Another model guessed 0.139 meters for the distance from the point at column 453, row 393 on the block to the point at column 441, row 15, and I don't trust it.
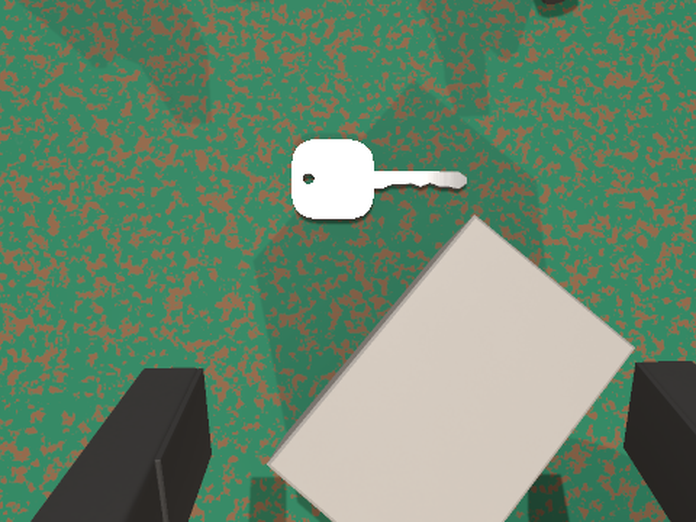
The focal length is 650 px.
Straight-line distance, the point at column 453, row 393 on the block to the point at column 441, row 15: 0.143 meters.
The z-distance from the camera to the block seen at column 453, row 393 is 0.155 meters.
